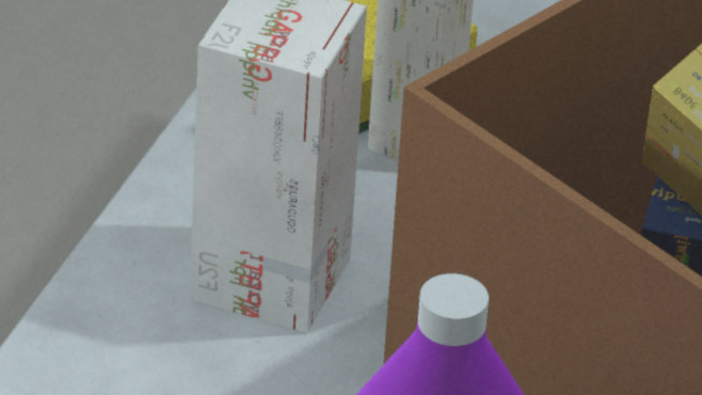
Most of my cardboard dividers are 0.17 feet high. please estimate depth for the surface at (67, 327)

around 7.5 feet

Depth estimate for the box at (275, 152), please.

around 7.2 feet

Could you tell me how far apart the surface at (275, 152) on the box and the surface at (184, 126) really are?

around 0.7 feet

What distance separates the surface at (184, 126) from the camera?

around 7.9 feet

